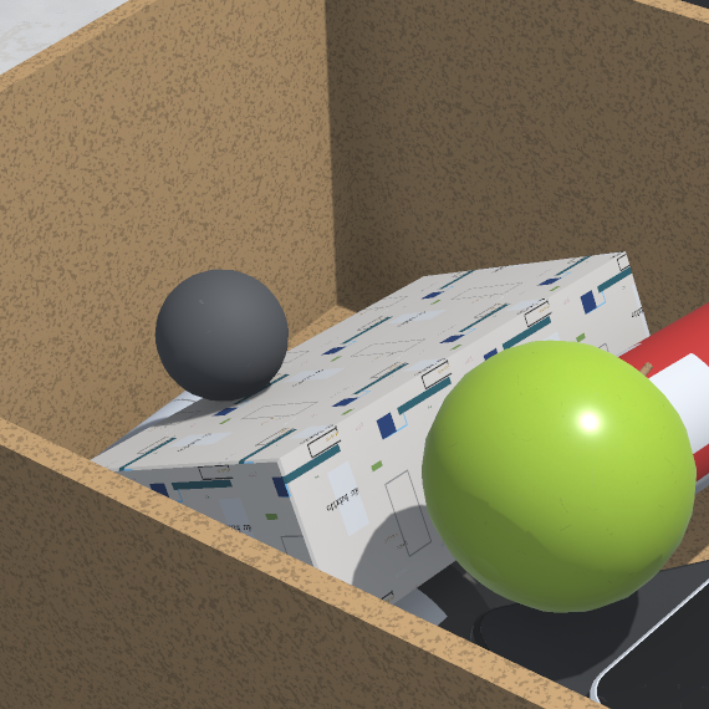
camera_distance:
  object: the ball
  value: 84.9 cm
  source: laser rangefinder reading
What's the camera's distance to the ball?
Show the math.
Depth = 84.9 cm (as stated)
There's nothing to calculate: the depth is 84.9 cm.
